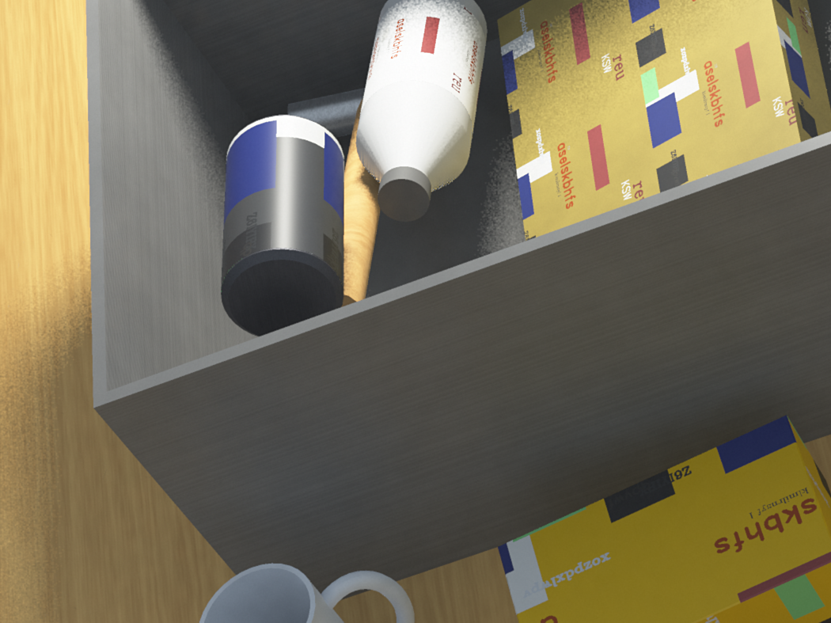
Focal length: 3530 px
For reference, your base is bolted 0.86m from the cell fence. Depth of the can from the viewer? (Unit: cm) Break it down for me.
Real size ~ 6.5 cm
Edges: (223, 225), (343, 225)
Size in pixels = 343 - 223 = 120 px
Distance = focal length * real size / size in pixels = 3530 * 6.5 / 120 = 191.2 cm
